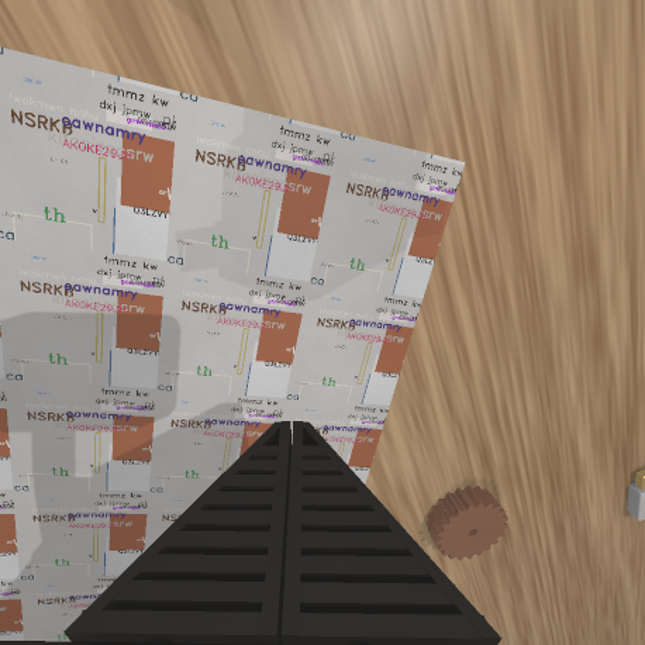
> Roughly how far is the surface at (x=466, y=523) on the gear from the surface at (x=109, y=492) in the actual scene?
around 19.6 cm
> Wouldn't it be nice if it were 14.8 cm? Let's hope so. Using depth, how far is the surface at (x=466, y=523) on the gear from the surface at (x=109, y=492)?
around 19.6 cm
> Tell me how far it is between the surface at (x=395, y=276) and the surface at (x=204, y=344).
around 9 cm
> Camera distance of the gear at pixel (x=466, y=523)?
around 21 cm
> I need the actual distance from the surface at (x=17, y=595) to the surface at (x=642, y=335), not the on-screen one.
around 36.4 cm
